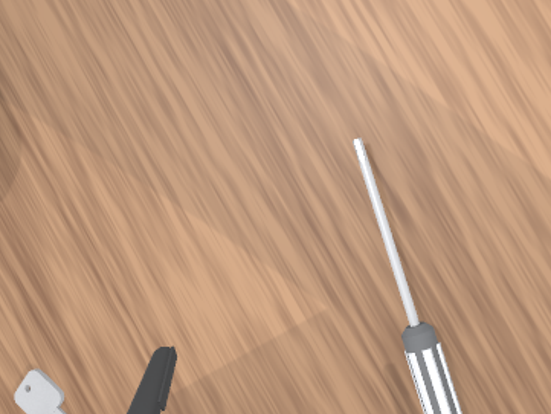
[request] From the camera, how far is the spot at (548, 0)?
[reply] Somewhere near 21.6cm.
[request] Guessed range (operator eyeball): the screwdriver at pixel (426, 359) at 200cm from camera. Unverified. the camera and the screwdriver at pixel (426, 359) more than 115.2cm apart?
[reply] nope
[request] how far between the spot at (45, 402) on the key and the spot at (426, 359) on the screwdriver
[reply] Approximately 21.2cm.
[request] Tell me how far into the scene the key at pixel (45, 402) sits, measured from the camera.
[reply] Its depth is about 30.9cm.
